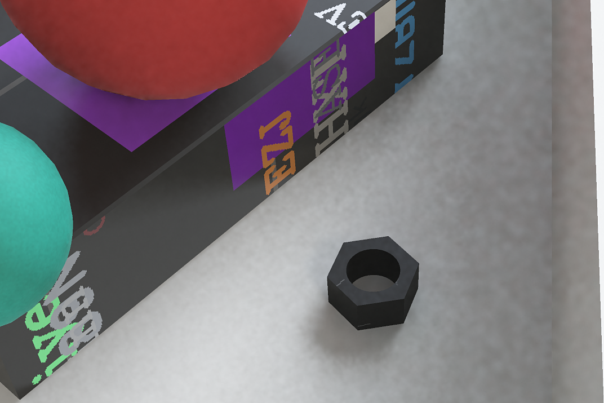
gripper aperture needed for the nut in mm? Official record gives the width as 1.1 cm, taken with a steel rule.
11 millimetres
